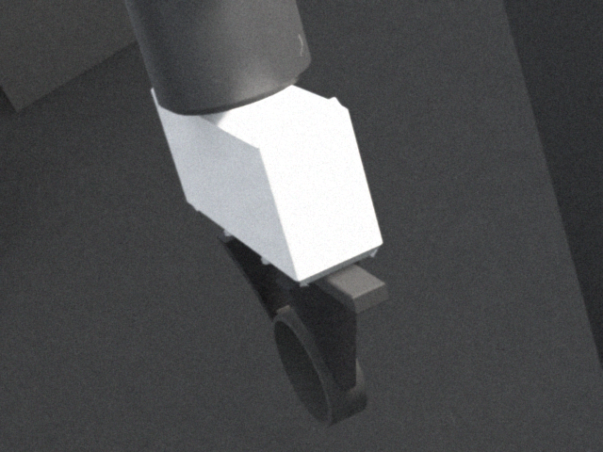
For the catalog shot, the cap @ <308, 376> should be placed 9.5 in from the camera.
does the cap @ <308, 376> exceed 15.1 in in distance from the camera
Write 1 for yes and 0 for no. 1
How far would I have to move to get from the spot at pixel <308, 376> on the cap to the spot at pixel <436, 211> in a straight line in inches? 62.8
